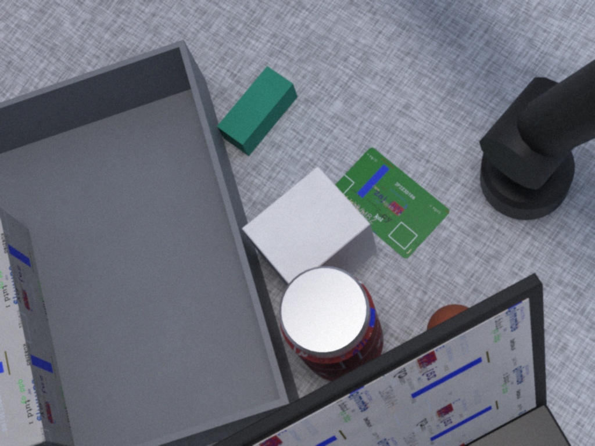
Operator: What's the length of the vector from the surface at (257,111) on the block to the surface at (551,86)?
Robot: roughly 0.245 m
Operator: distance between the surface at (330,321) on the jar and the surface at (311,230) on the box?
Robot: roughly 0.09 m
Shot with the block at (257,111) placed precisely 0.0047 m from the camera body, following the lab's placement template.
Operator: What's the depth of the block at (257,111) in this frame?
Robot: That 0.0047 m doesn't fit this picture. I'd estimate 0.779 m.
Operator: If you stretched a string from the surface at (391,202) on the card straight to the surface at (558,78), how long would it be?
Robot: roughly 0.172 m
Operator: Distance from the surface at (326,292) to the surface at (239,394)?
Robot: roughly 0.154 m
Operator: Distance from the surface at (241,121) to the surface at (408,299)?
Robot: roughly 0.199 m
